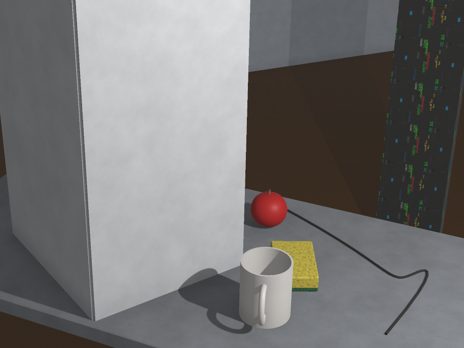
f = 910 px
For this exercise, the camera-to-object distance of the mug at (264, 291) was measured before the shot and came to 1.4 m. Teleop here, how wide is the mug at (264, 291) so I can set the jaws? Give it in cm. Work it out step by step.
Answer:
Depth ~ 140.0 cm, as given
Endpoints: (240, 286), (291, 288)
Size in the image = sqrt((291 - 240)**2 + (288 - 286)**2) = 51 px
Physical size = depth * size in the image / focal length = 140.0 * 51 / 910 = 7.8 cm
